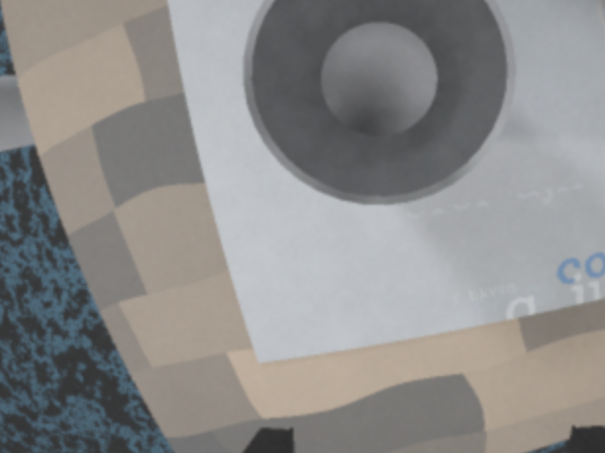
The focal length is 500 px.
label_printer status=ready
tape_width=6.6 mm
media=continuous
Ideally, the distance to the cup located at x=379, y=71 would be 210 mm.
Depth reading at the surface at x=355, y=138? approximately 234 mm
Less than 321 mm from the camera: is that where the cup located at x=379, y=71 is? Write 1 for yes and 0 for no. 1
